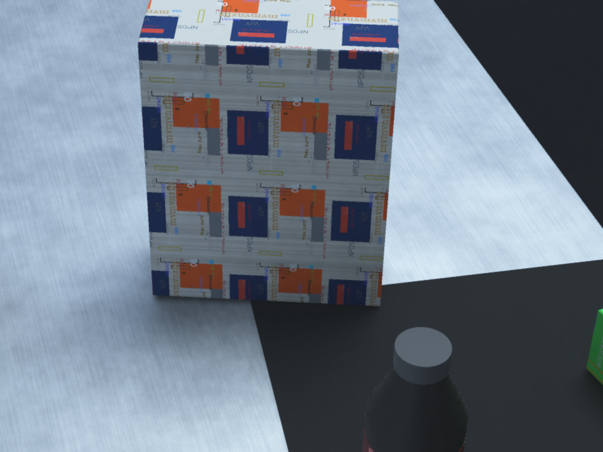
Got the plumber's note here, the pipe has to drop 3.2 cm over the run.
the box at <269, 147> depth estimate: 92.9 cm
